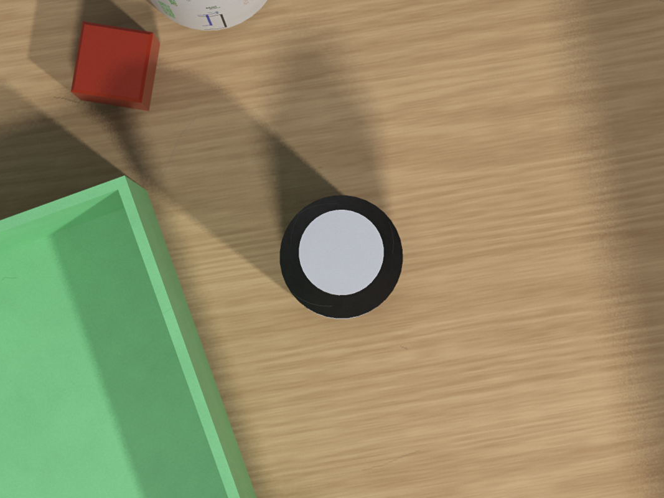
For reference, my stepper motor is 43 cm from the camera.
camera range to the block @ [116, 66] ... 70.5 cm
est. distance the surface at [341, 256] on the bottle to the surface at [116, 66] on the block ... 16.3 cm
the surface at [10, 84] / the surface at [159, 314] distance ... 11.9 cm
